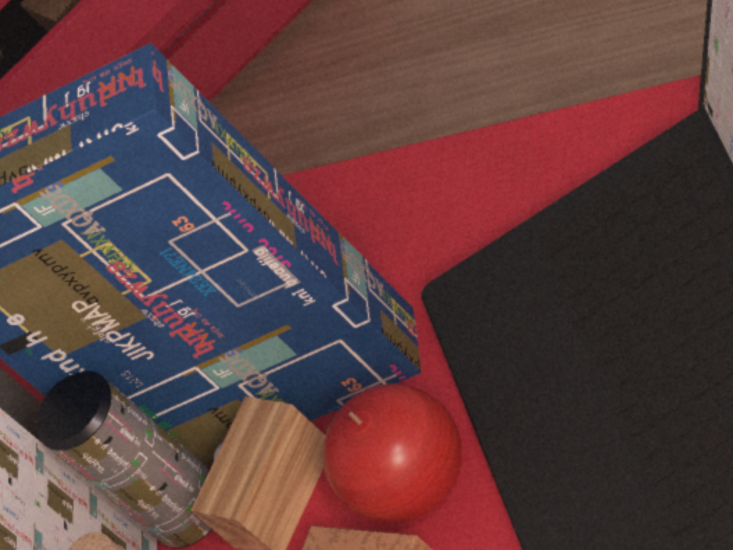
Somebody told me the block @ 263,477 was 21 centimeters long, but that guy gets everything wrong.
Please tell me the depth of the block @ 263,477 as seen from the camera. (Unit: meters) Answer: 2.12 metres
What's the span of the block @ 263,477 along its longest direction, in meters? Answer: 0.09 metres
